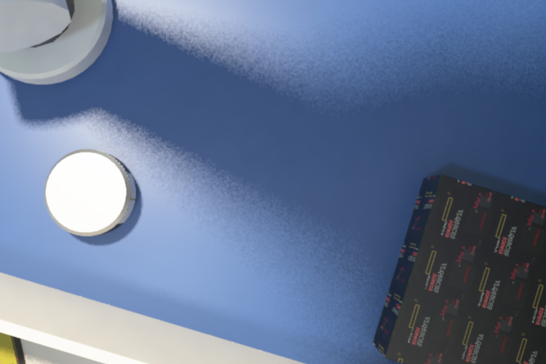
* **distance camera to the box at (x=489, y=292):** 23.4 inches
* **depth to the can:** 24.8 inches
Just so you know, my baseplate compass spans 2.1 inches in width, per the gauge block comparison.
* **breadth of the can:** 3.5 inches
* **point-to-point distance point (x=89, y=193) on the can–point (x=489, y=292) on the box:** 15.3 inches
